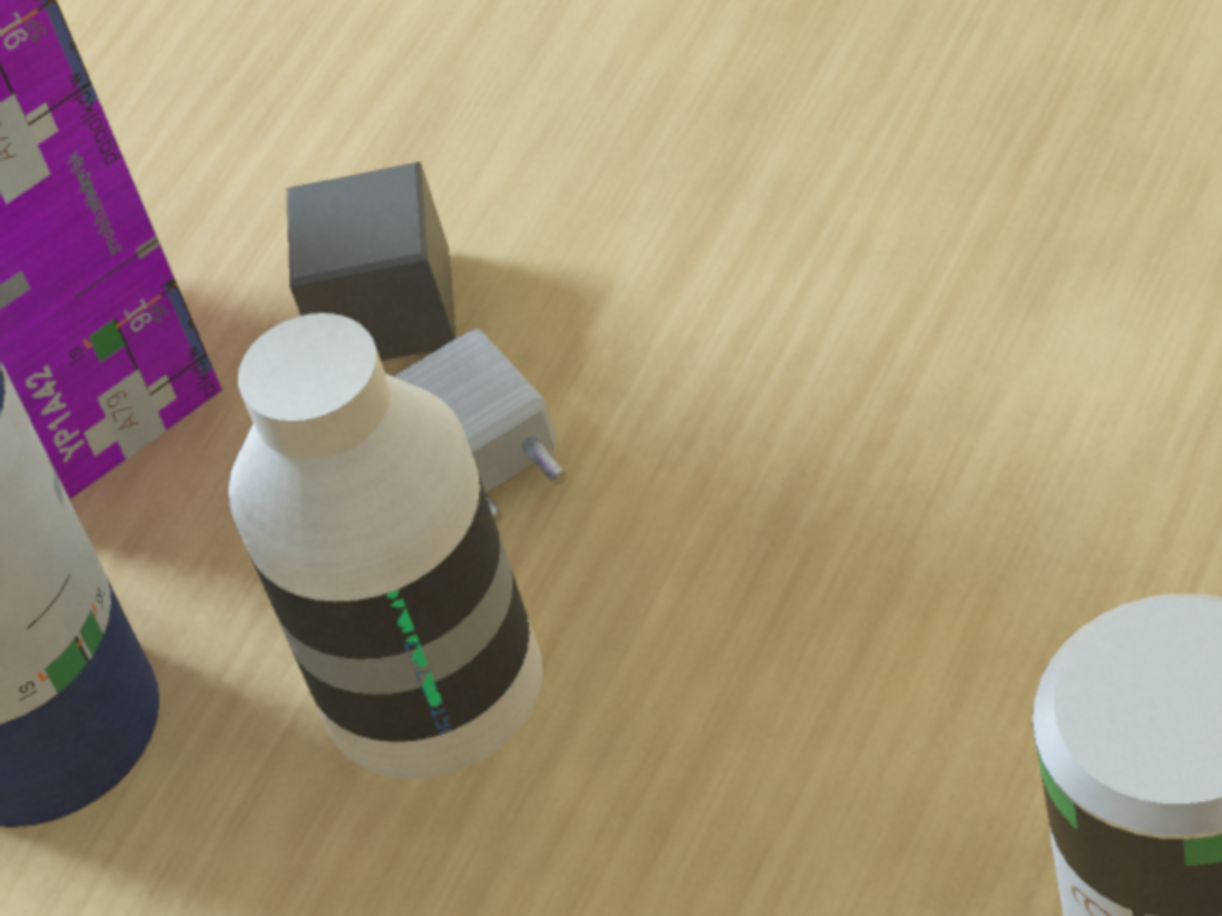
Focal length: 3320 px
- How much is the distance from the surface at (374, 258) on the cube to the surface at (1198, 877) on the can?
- 12.9 inches
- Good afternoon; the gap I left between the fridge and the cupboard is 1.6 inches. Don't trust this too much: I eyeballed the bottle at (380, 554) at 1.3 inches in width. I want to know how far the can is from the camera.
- 23.2 inches
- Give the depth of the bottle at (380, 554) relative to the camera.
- 28.2 inches
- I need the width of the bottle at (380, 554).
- 2.1 inches
